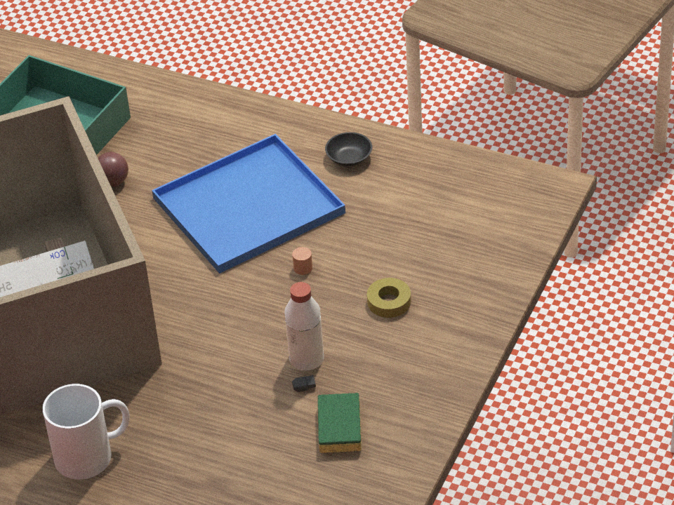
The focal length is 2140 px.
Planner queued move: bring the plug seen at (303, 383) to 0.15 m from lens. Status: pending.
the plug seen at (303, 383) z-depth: 3.16 m.
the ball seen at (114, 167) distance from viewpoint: 3.47 m.
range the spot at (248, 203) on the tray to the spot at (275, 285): 0.19 m.
